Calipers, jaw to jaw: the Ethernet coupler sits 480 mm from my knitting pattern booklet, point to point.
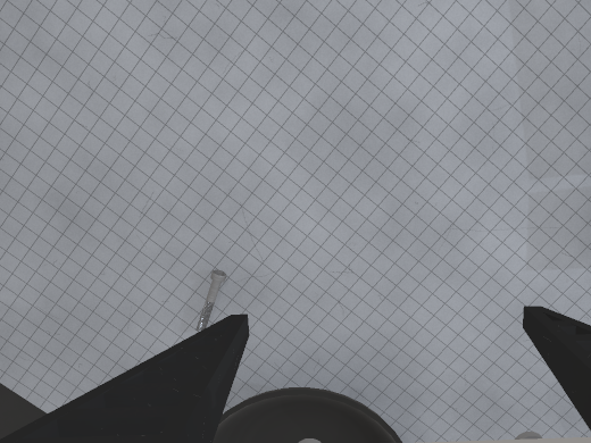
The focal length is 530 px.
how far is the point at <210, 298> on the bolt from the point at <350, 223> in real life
84 mm
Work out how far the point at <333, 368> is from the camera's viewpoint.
295 mm
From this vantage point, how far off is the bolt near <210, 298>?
286 mm
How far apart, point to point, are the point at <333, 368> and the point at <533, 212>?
138 mm
